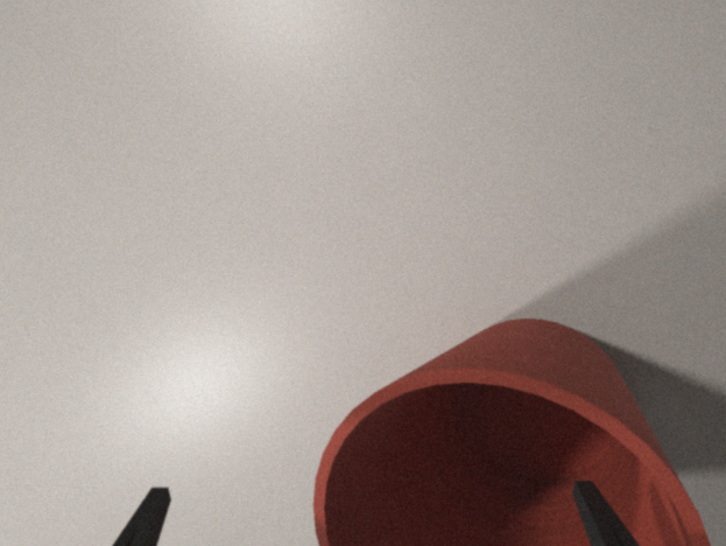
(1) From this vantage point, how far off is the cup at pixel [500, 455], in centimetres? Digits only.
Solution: 20.1
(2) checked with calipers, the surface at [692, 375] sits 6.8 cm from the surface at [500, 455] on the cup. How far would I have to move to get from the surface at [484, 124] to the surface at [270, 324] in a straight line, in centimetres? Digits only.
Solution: 11.5
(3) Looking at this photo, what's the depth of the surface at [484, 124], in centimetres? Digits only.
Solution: 18.6
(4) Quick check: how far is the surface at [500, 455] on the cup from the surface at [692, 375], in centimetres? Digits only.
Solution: 6.8
